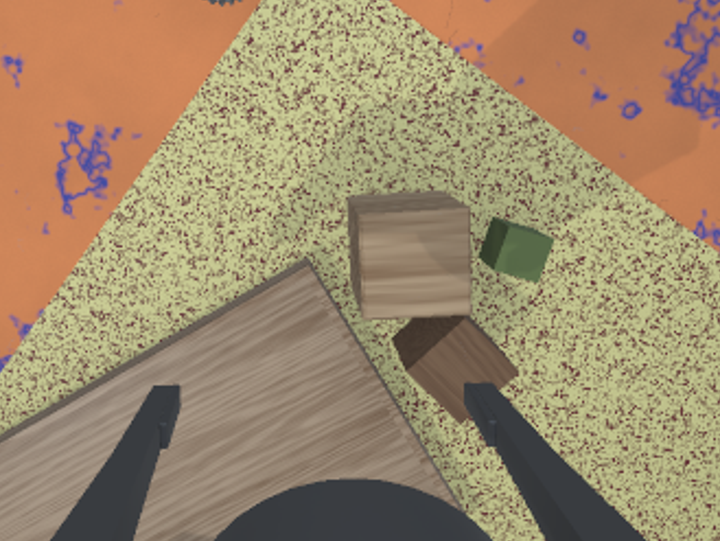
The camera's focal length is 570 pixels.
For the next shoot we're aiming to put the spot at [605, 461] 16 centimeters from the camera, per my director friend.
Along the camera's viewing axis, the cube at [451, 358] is 22.1 centimeters out.
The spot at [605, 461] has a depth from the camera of 27.7 centimeters.
